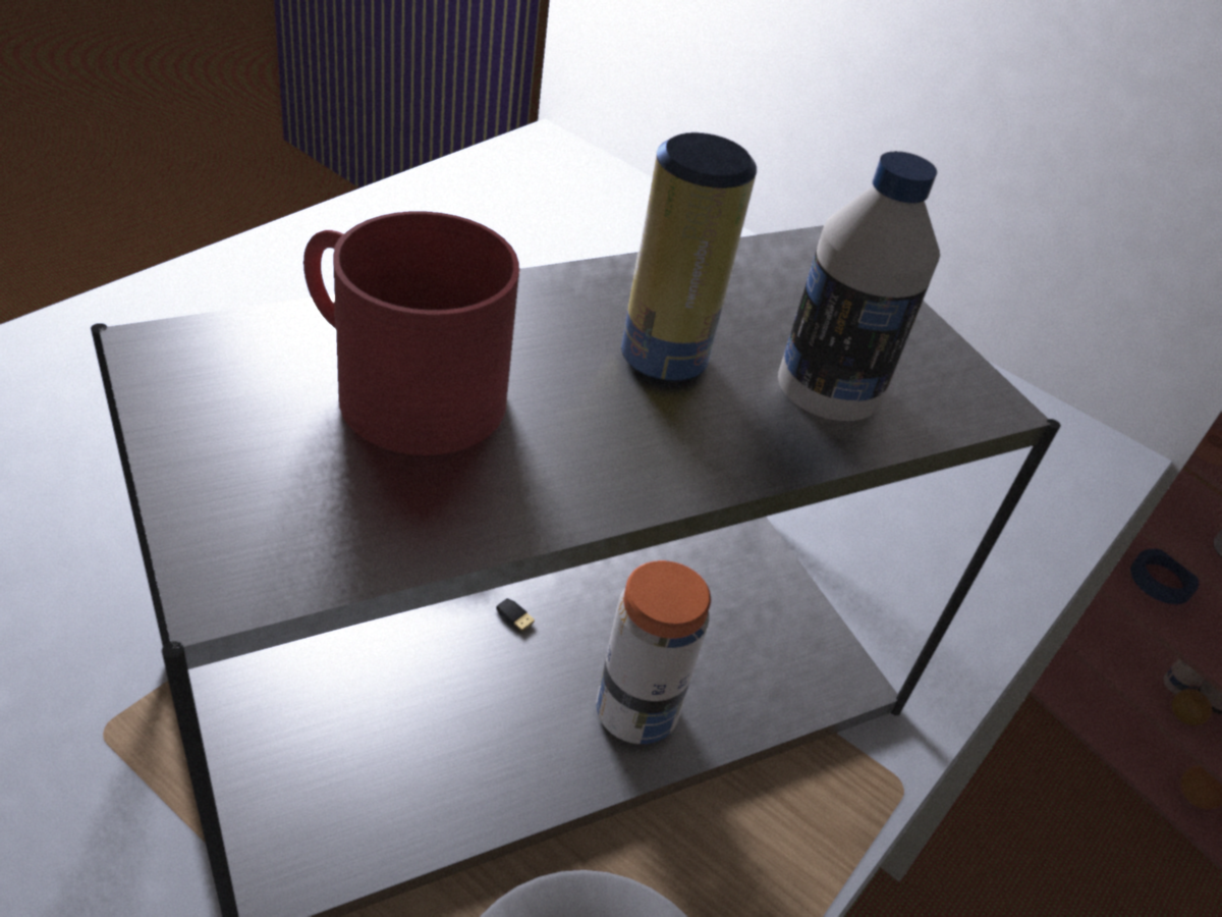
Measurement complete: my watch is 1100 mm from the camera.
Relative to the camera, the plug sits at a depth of 853 mm.
